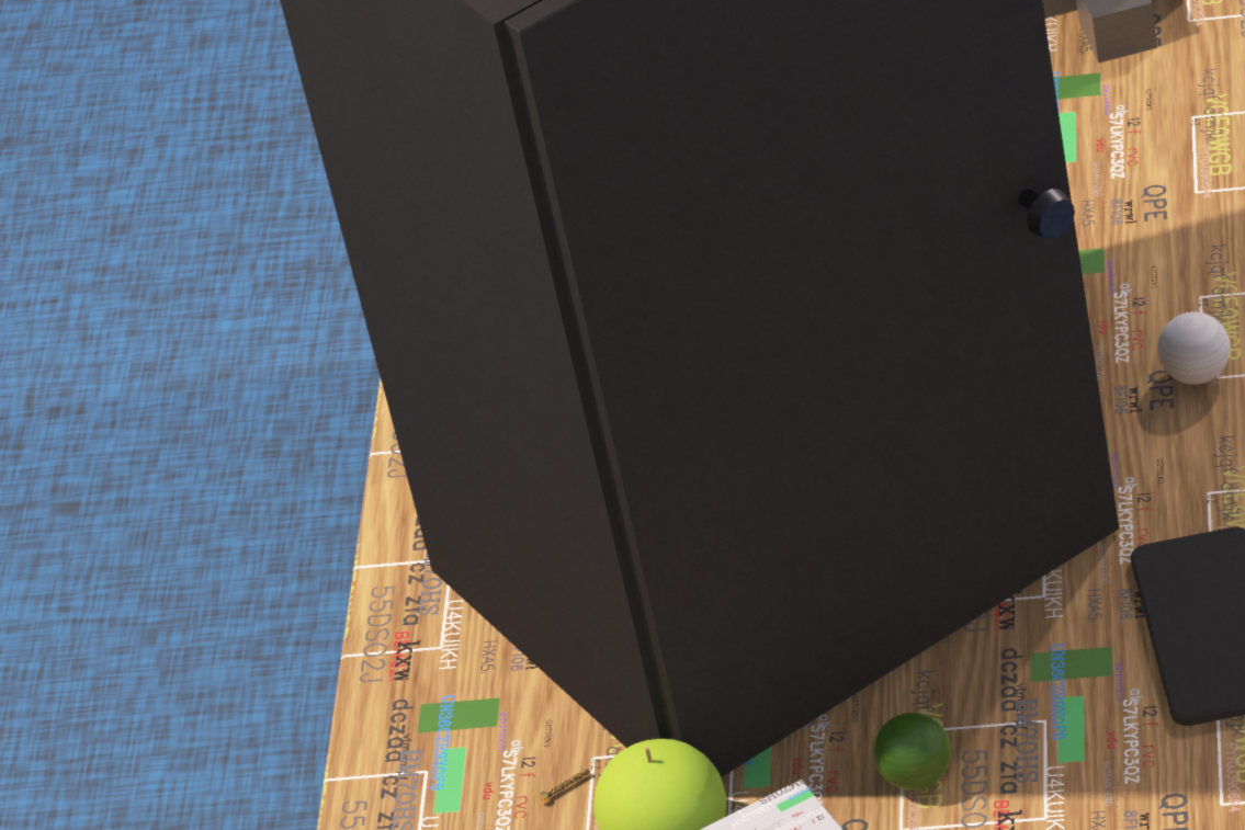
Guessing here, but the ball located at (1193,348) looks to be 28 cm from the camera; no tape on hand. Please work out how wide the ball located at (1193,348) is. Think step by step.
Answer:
Depth ≈ 305.2 cm
Edges: (1158, 348), (1229, 348)
Apparent size = 1229 − 1158 = 71 px
Focal length ≈ 5170 px
Physical size = depth × apparent size ÷ focal length = 305.2 × 71 ÷ 5170 = 4.2 cm
